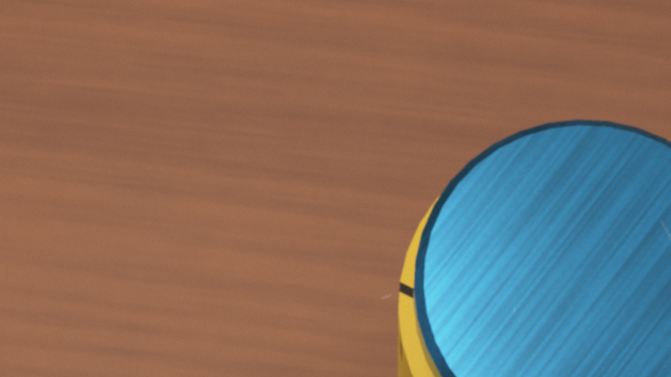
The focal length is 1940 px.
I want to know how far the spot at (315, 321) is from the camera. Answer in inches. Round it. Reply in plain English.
The distance between the lens and the spot at (315, 321) is 21 in.
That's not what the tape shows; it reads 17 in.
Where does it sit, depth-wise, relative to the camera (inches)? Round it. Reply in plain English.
Seen from the camera, the spot at (315, 321) lies at a depth of 17 in.
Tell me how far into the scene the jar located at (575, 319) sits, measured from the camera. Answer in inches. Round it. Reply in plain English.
The jar located at (575, 319) is at a depth of 12 in.
